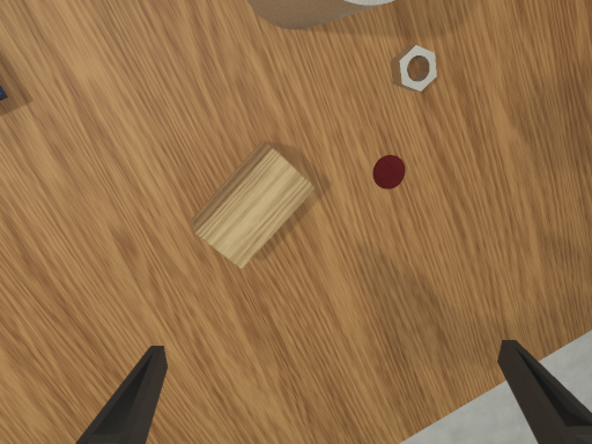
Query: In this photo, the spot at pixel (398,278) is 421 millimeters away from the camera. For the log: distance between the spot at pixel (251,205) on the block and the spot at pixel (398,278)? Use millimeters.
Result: Approximately 166 millimeters
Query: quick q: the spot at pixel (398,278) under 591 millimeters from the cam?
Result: Yes
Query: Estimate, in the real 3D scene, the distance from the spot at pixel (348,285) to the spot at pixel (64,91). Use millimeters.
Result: Approximately 260 millimeters
